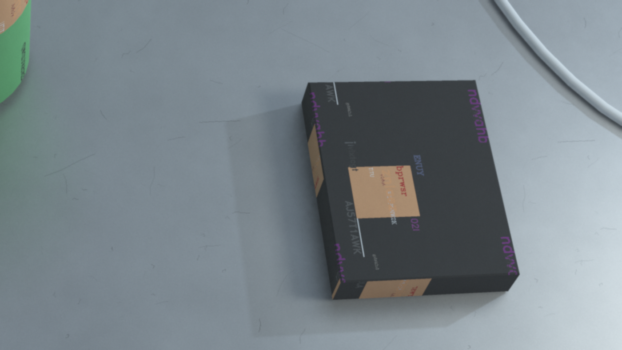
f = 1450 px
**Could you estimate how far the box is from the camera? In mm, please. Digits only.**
758

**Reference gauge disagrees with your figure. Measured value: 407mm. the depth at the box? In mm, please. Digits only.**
407

